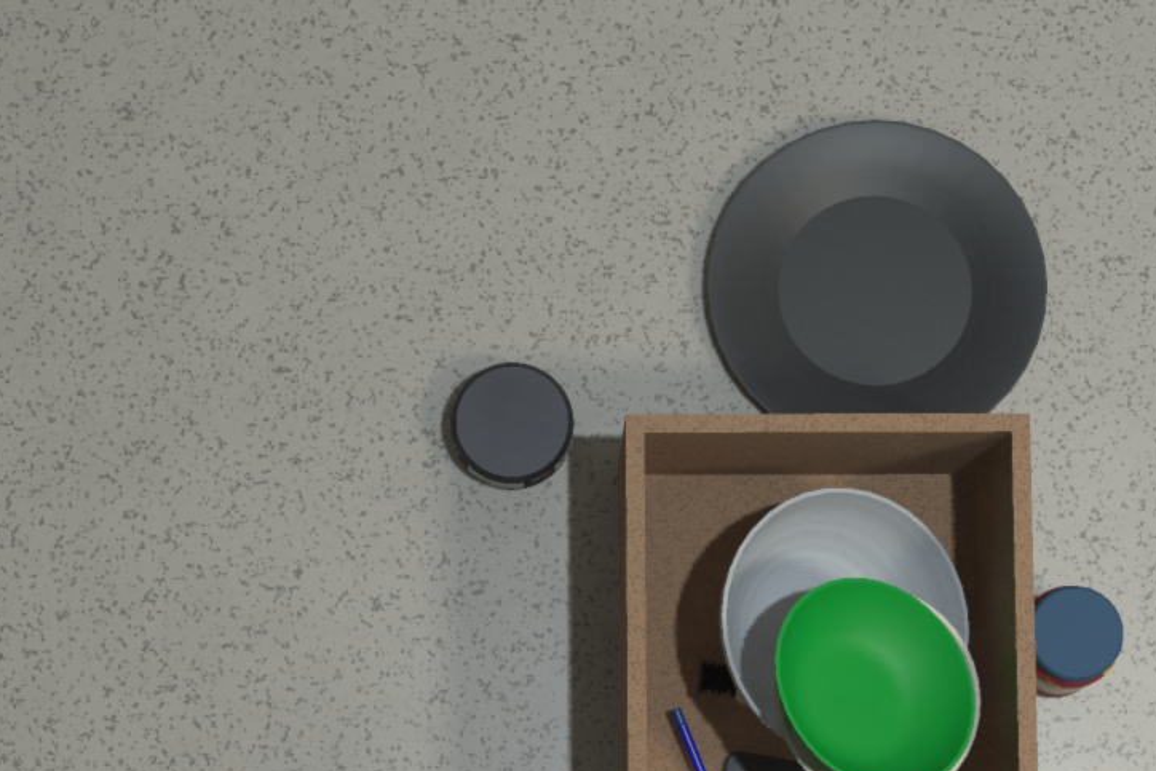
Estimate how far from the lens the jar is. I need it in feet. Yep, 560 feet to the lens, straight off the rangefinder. That 560 feet doesn't fit this picture. I'd estimate 6.7 feet.
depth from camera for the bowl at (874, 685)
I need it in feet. 6.6 feet
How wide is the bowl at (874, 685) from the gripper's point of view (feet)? 0.5 feet
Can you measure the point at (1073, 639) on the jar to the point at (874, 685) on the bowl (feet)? 0.5 feet
